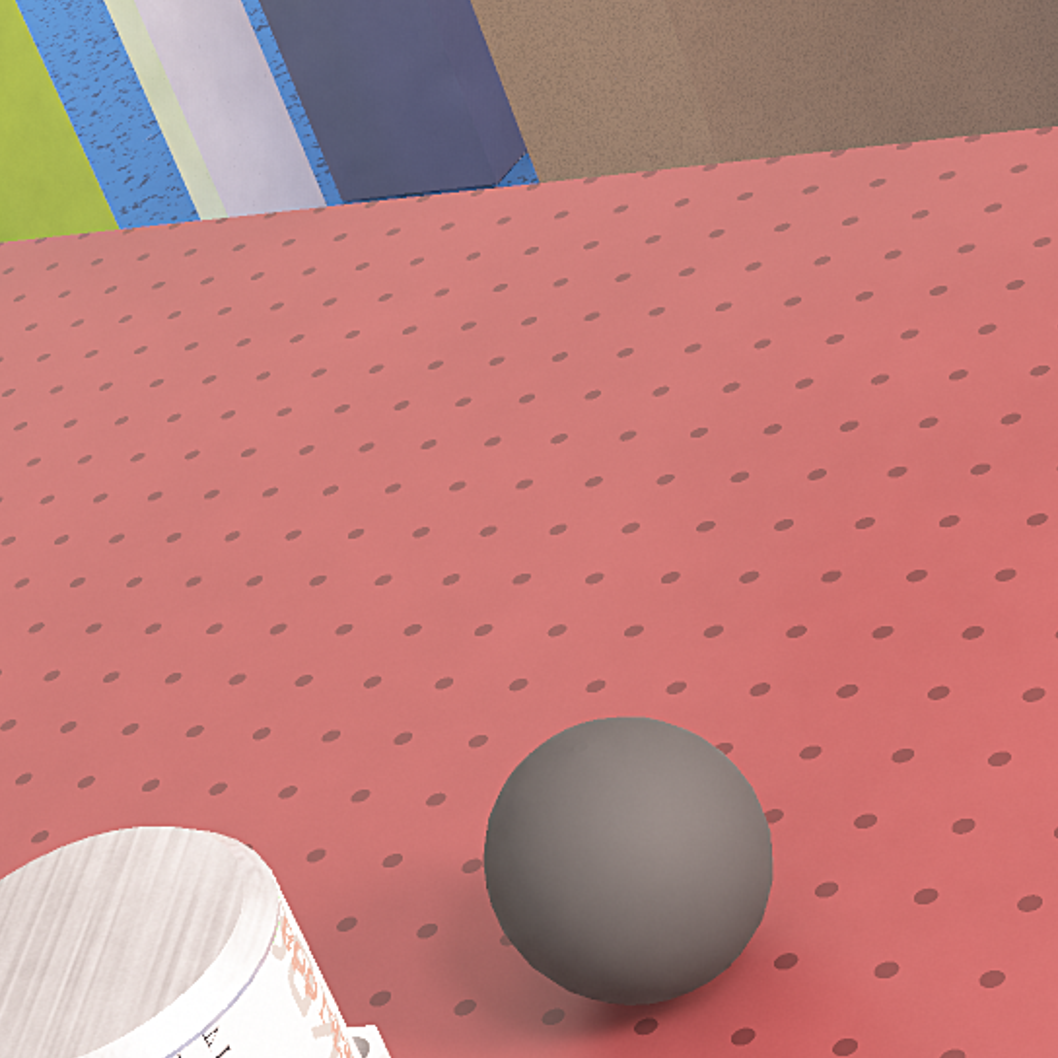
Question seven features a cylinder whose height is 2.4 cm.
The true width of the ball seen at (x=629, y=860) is 5.5 cm.
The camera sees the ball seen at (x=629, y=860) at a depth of 55.7 cm.
